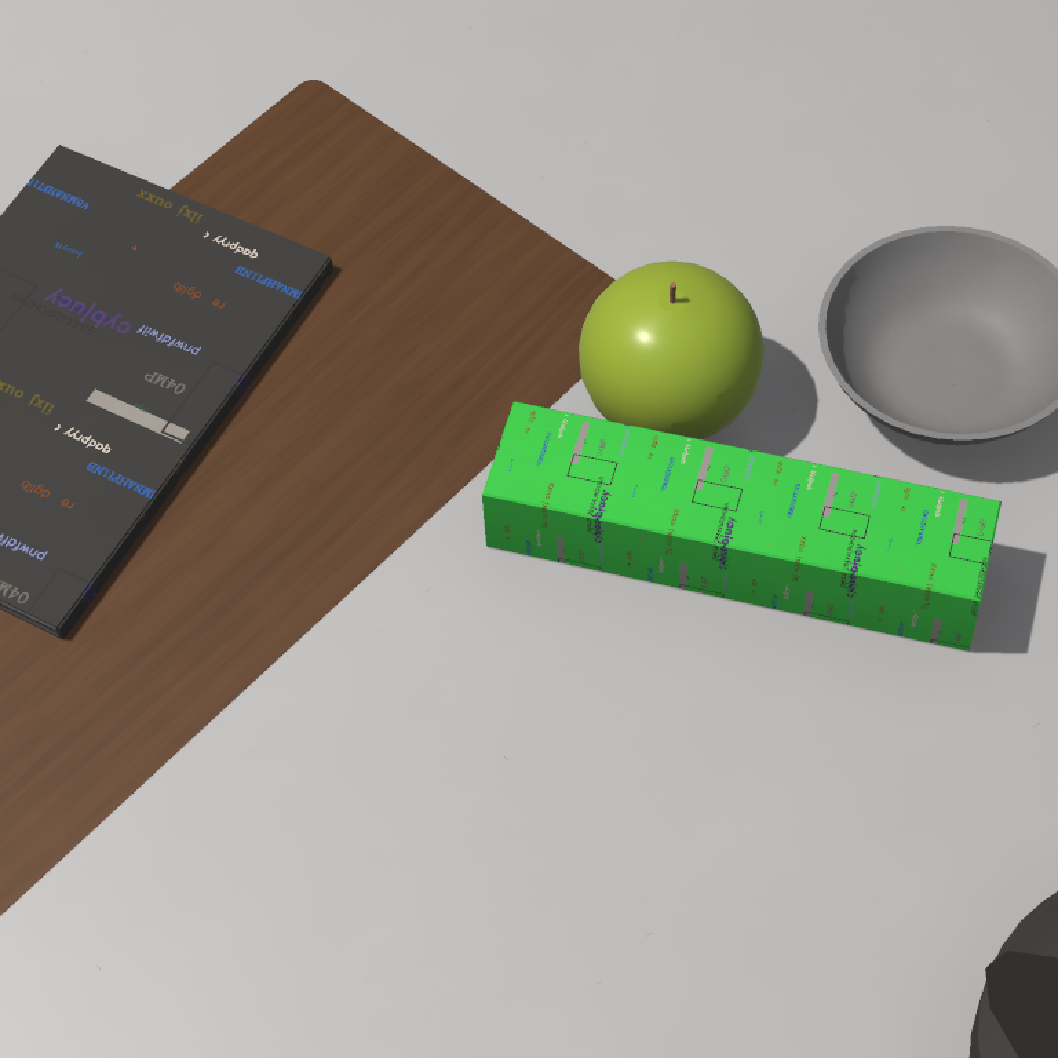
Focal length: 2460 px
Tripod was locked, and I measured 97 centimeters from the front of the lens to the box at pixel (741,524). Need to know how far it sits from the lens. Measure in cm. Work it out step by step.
Distance from the camera = 97.0 cm (given)
There's nothing to calculate: the depth is 97.0 cm.
